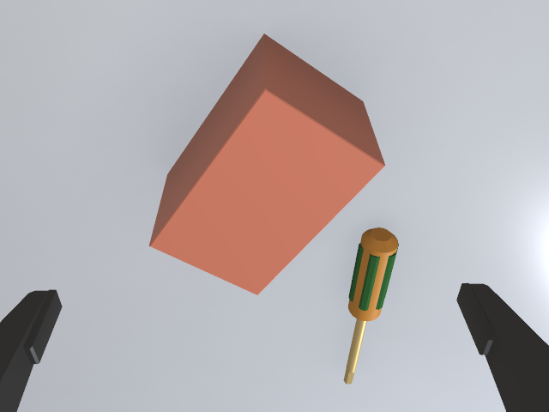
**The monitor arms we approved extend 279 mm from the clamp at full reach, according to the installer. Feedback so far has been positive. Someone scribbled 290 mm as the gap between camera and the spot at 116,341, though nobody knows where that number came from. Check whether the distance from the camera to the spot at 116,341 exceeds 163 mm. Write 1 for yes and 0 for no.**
1

